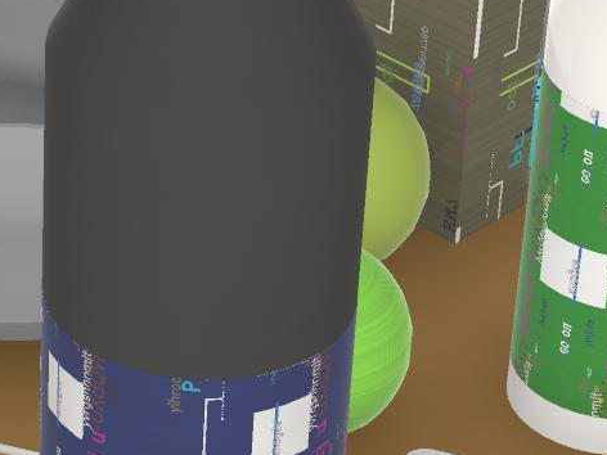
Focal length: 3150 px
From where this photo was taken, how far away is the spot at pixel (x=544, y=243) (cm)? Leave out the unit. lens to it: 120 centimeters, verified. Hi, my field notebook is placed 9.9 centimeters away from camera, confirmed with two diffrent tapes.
120

